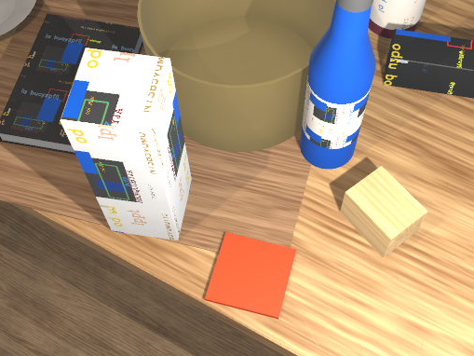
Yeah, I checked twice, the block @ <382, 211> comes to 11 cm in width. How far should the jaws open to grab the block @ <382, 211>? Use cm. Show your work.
Physical span = 11.0 cm (your figure)
So the width is 11.0 cm.
